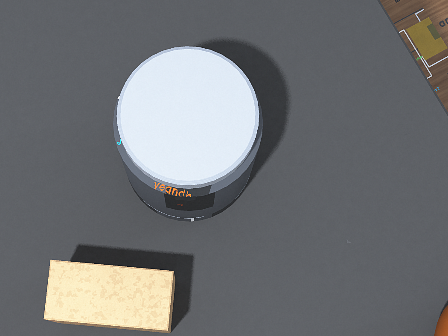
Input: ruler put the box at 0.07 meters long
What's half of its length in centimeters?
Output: 3.5 cm
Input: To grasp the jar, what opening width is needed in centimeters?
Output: ~7.9 cm
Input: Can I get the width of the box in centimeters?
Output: ~3.4 cm
